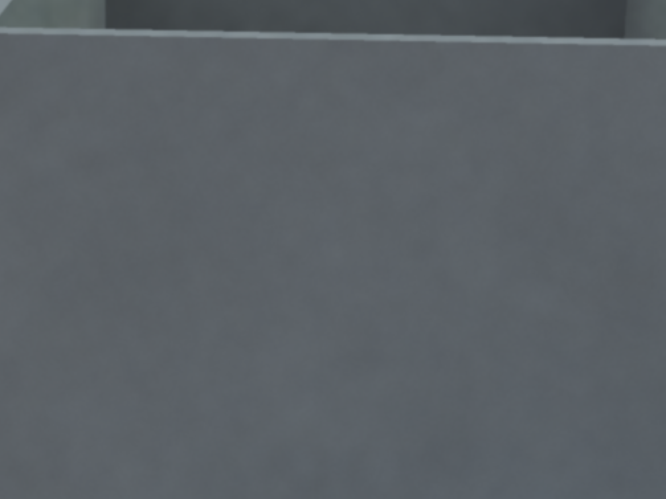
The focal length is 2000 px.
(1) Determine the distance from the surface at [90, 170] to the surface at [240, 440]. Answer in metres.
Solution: 0.07 metres
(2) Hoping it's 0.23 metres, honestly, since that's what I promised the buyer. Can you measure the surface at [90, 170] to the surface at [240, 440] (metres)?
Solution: 0.07 metres
